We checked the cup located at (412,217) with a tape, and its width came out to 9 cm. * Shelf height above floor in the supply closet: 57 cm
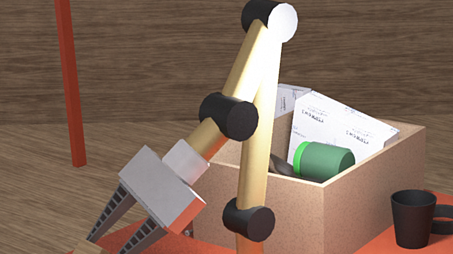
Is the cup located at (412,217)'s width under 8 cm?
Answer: No.
